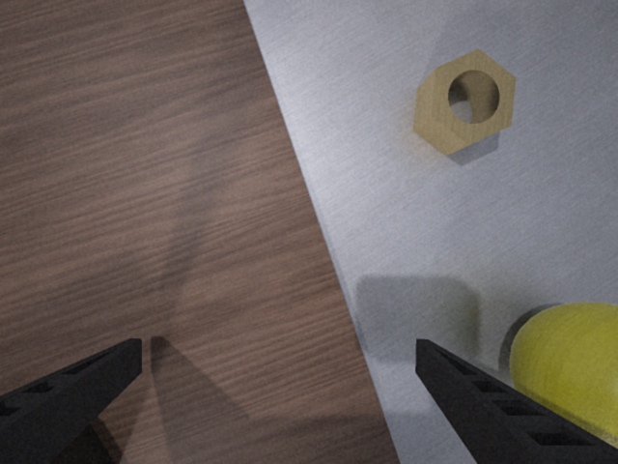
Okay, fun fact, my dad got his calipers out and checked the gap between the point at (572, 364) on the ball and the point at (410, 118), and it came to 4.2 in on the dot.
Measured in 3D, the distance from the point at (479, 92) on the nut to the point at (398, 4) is 2.1 in.
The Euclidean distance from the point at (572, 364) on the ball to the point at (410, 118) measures 4.2 in.
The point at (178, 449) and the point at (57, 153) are 5.3 in apart.
